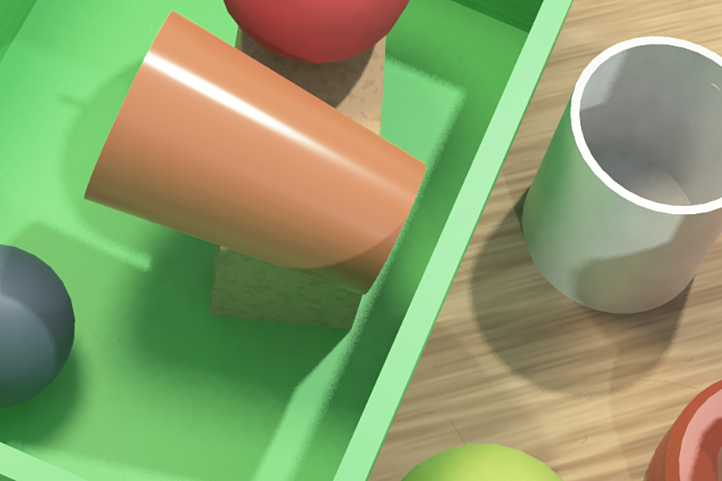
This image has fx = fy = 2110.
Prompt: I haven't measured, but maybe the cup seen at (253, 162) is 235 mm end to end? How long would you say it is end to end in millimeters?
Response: 97 mm.

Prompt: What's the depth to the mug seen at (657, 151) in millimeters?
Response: 819 mm.

